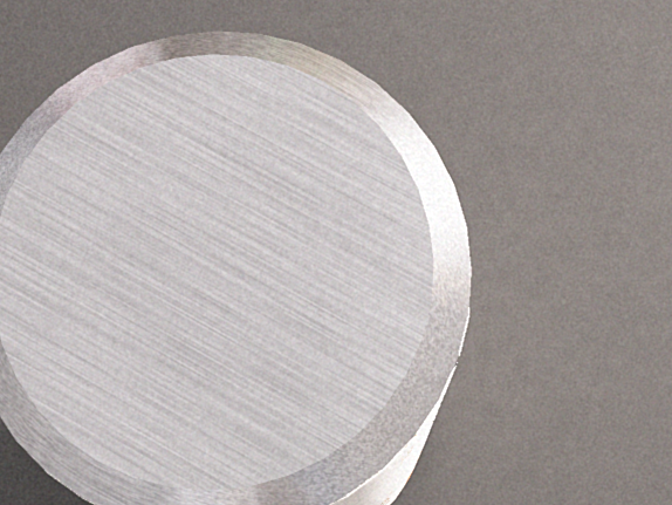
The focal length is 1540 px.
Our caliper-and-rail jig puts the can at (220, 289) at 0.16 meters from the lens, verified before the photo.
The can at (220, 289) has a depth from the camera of 0.16 meters.
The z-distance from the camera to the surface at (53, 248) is 0.161 meters.
